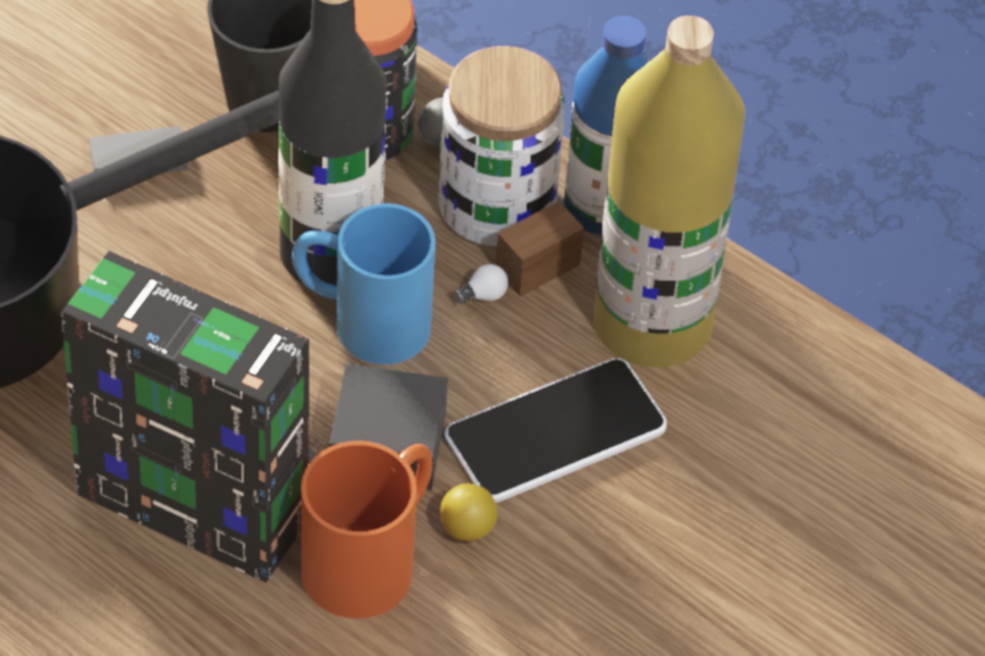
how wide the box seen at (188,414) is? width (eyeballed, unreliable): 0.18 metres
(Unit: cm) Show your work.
Depth: about 234.6 cm
Edges: (66, 362), (306, 469)
Size in the image = sqrt((306 - 66)^2 + (469 - 362)^2) = 263 px
Focal length: about 3480 px
Physical size = depth * size in the image / focal length = 234.6 * 263 / 3480 = 17.7 cm
